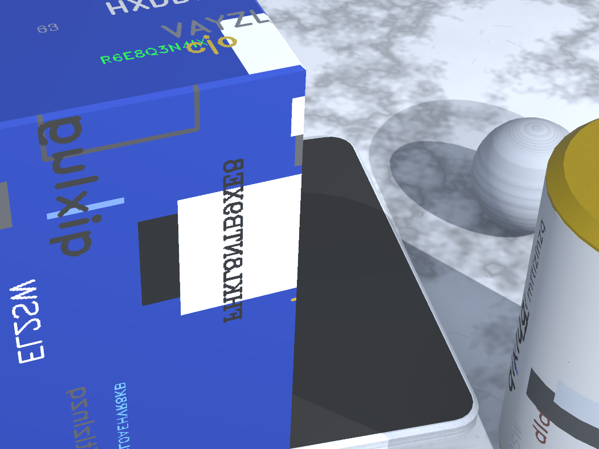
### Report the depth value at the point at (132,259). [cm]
Roughly 24.5 cm from the viewpoint.

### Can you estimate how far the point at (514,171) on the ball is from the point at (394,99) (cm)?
I get 10.5 cm.

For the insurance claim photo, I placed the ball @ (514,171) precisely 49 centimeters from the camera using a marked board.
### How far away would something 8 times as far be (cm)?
It works out to 392 cm.

